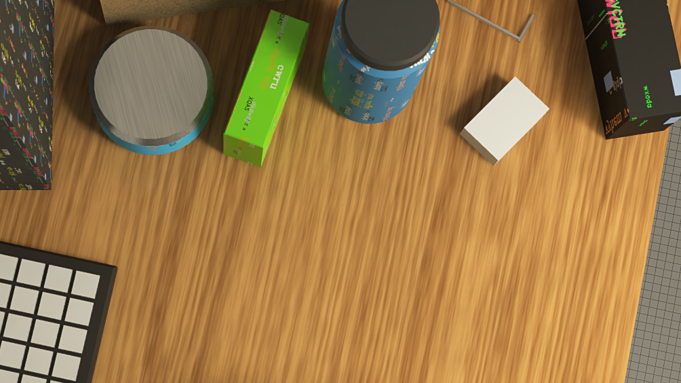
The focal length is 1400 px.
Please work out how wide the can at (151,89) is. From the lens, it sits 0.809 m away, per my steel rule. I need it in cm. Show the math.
Distance ≈ 80.9 cm, as given
Edges: (89, 90), (213, 90)
Apparent size = 213 − 89 = 124 px
Actual size = distance × apparent size ÷ focal length = 80.9 × 124 ÷ 1400 = 7.2 cm
